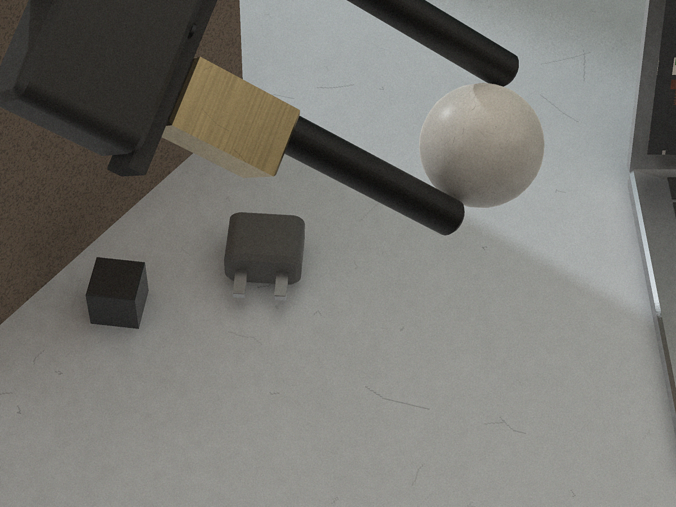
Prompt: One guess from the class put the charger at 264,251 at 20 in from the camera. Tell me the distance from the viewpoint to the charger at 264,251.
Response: About 31 in.

